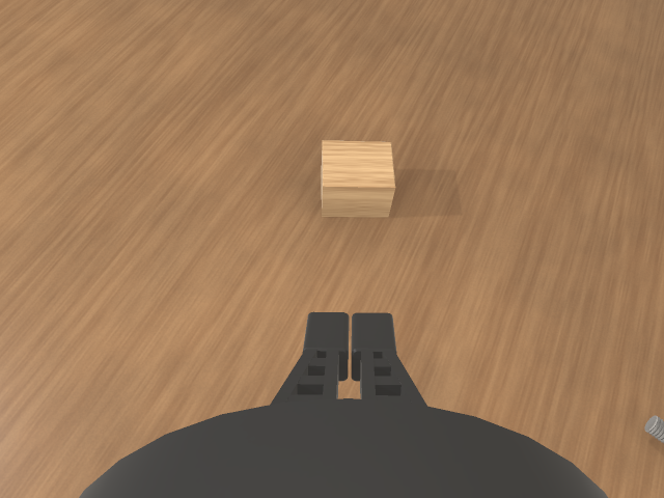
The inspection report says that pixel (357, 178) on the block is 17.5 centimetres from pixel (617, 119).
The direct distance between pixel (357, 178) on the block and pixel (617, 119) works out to 17.5 centimetres.
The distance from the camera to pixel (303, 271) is 24.4 centimetres.
